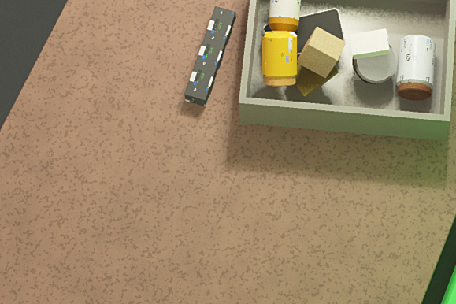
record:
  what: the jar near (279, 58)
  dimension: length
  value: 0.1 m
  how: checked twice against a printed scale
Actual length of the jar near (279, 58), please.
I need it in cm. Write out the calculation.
Real size ≈ 10.0 cm, as given
So the length is 10.0 cm.
